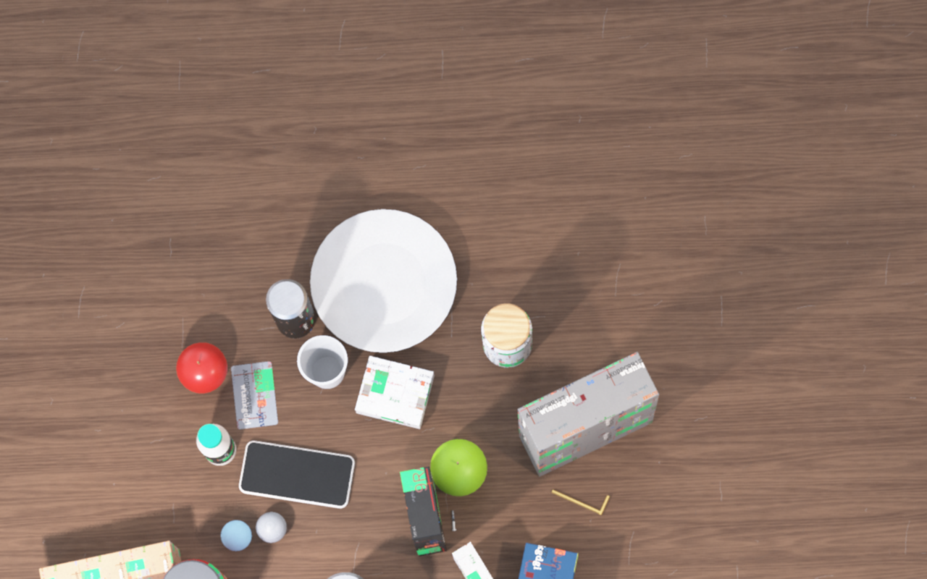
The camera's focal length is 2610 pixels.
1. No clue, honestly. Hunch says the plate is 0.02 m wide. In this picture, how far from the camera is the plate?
around 3.5 m
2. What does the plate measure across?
around 0.19 m
